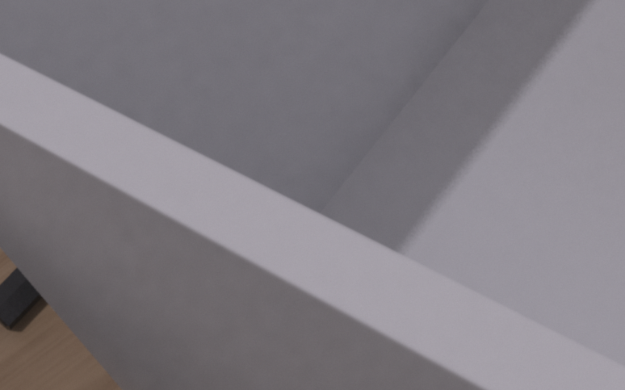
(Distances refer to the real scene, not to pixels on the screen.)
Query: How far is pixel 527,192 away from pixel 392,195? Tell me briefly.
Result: Going straight from pixel 527,192 to pixel 392,195 covers 28 millimetres.
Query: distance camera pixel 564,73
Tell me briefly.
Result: The distance from the camera to pixel 564,73 is 307 millimetres.
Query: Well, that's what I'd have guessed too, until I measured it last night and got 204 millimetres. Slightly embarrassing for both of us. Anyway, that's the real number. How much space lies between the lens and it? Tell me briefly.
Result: The distance between the lens and pixel 564,73 is 204 millimetres.
